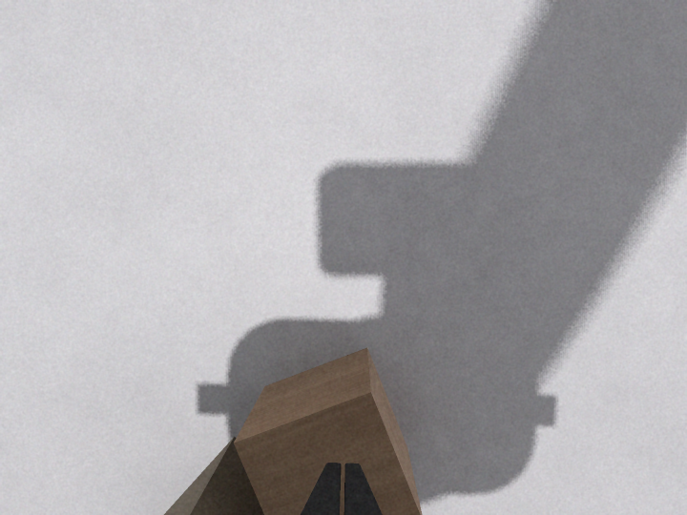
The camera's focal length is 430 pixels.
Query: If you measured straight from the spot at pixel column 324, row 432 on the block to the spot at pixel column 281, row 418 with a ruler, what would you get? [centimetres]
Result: 1.4 cm
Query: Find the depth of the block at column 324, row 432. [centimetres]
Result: 11.4 cm
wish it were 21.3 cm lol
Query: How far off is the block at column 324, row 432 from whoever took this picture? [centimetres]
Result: 11.4 cm
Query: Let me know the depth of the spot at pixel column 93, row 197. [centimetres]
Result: 15.1 cm
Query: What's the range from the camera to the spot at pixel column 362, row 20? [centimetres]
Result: 14.2 cm
